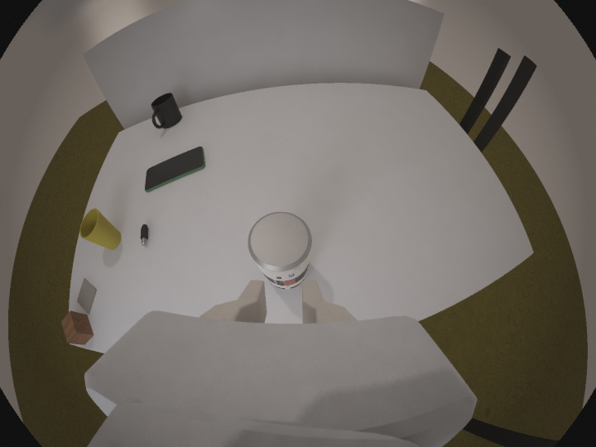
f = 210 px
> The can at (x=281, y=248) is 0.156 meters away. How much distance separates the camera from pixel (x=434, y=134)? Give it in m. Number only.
0.364
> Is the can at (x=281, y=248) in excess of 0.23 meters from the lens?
No.
